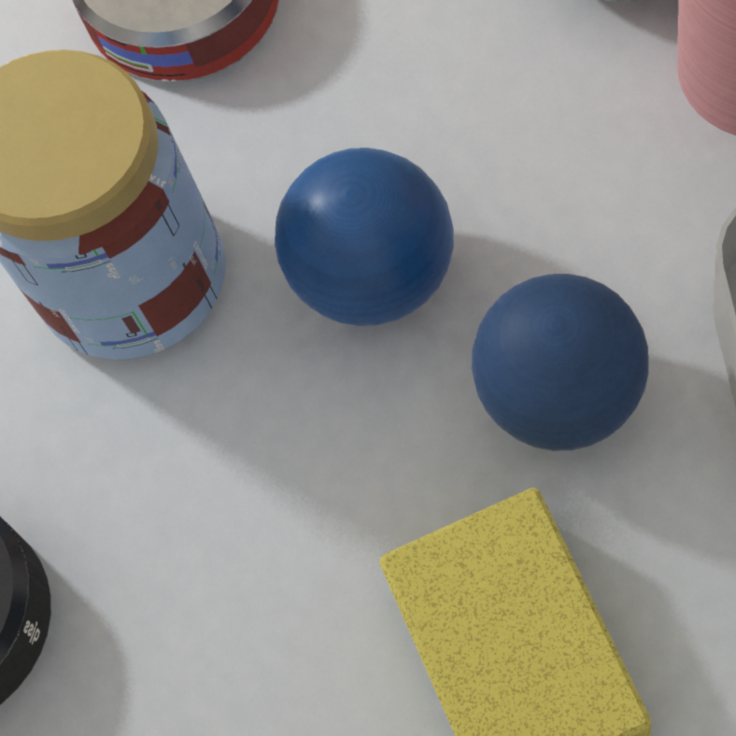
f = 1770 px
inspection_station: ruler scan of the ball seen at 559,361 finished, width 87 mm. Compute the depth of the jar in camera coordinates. 818 mm
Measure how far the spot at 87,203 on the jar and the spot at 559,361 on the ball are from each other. 232 mm
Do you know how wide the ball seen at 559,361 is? 87 mm
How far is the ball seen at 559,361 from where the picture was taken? 853 mm
